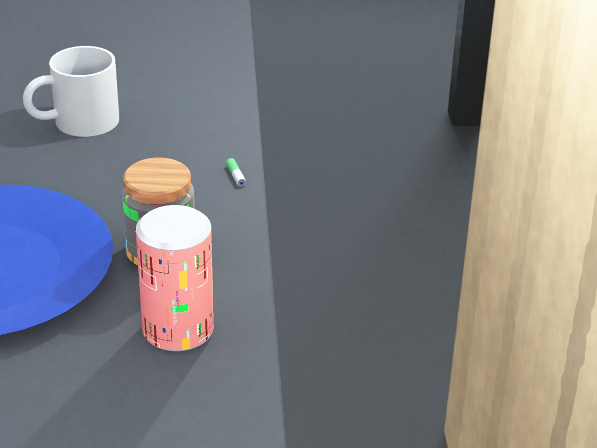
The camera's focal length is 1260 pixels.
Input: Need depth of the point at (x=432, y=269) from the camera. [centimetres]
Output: 272.4
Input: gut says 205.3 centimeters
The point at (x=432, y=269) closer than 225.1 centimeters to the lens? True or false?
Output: false
